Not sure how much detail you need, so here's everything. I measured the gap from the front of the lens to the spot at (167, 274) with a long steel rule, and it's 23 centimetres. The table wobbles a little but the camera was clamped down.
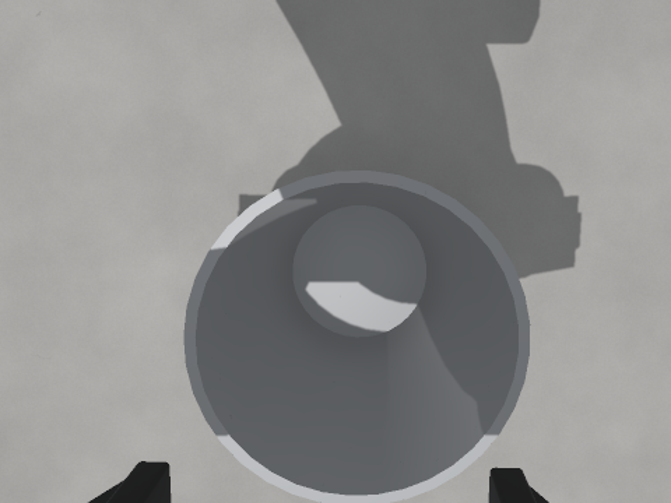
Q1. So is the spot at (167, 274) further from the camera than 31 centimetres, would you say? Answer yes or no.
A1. no

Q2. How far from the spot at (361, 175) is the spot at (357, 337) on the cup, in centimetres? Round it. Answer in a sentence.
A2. I get 11 centimetres.

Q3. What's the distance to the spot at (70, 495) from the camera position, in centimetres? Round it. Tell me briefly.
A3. 24 centimetres.

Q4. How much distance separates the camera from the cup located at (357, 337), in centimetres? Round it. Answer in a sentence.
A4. The camera is 23 centimetres from the cup located at (357, 337).

